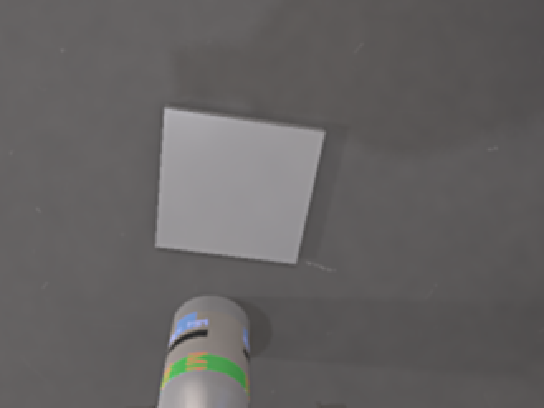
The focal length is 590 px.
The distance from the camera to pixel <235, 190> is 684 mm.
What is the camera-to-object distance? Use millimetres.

684 mm

